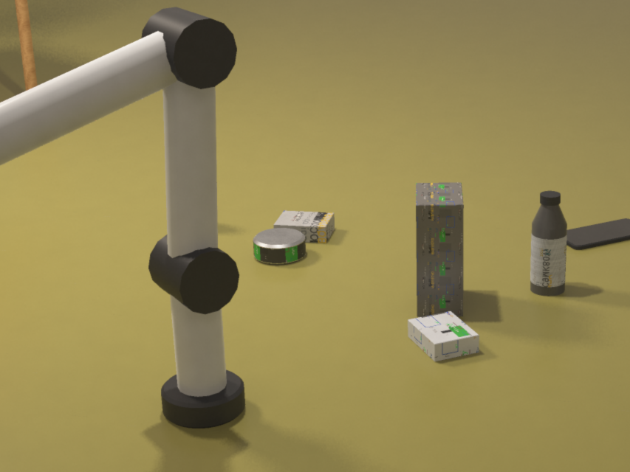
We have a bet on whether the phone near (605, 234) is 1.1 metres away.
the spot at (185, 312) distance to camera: 1.6 metres
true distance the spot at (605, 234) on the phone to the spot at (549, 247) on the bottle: 0.3 metres
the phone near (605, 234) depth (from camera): 2.1 metres
